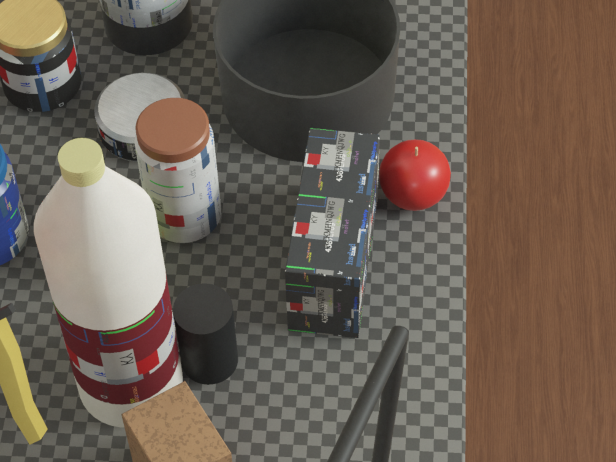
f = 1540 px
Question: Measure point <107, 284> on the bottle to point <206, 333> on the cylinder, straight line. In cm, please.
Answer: 15.2 centimetres

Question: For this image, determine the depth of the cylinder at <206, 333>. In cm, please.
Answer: 122.6 centimetres

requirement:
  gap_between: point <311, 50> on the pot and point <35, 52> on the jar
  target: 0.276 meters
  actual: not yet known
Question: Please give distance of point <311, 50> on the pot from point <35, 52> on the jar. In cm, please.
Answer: 27.2 centimetres

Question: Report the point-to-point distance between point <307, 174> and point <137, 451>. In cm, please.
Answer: 27.8 centimetres

